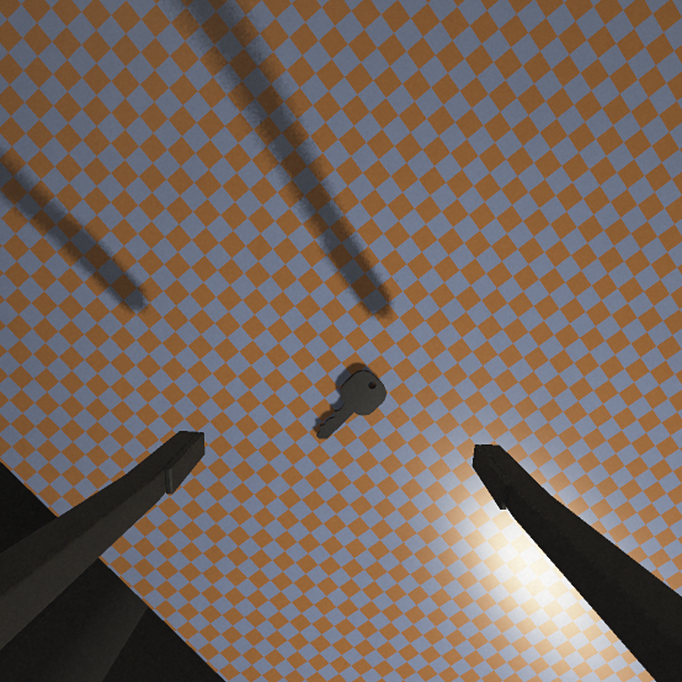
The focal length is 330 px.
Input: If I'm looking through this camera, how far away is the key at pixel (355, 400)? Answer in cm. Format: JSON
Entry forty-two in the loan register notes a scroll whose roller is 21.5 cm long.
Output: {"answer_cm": 17.7}
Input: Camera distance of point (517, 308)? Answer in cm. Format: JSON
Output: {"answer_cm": 17.3}
